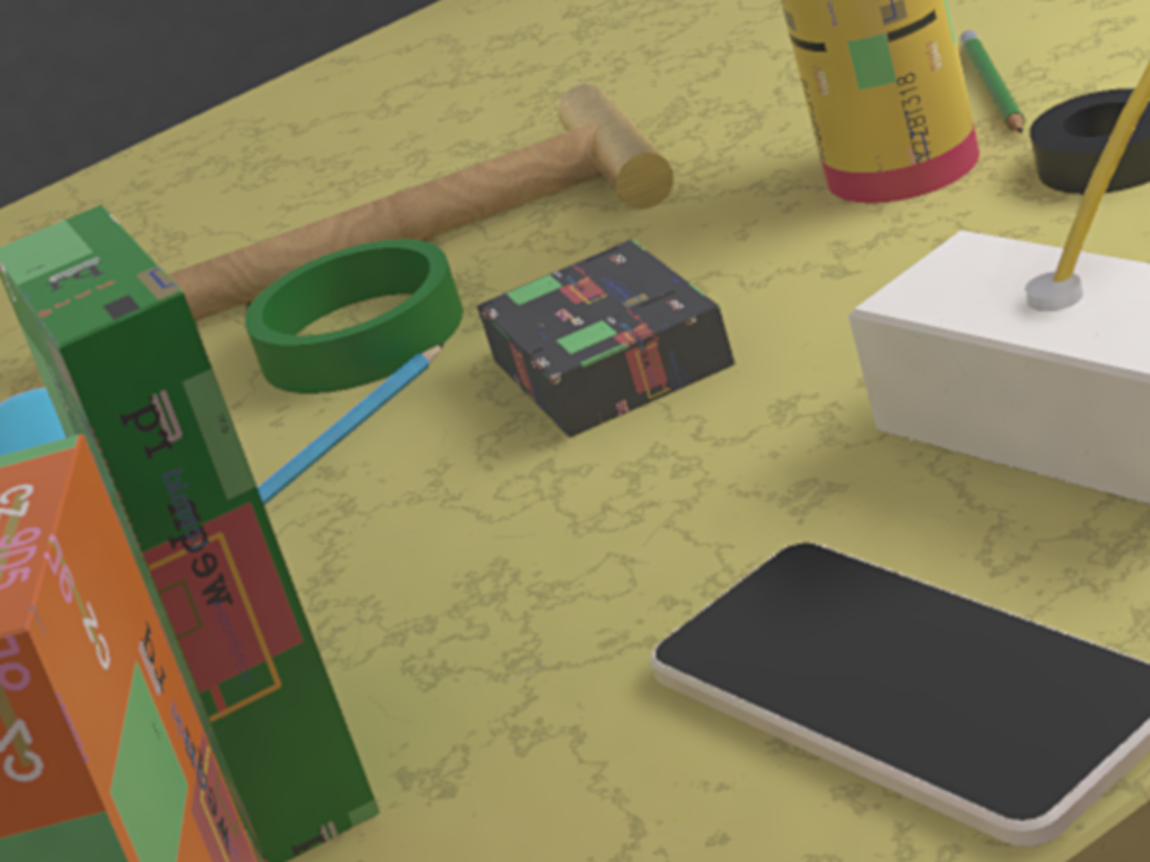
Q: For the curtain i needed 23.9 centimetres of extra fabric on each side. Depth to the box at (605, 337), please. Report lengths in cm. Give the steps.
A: Actual size ≈ 8.1 cm
Opposite edges: (511, 376), (704, 293)
Size in pixels = √((704 - 511)² + (376 - 293)²) = 210 px
Focal length ≈ 2290 px
Depth = focal length × actual size / size in pixels = 2290 × 8.1 / 210 = 88.3 cm
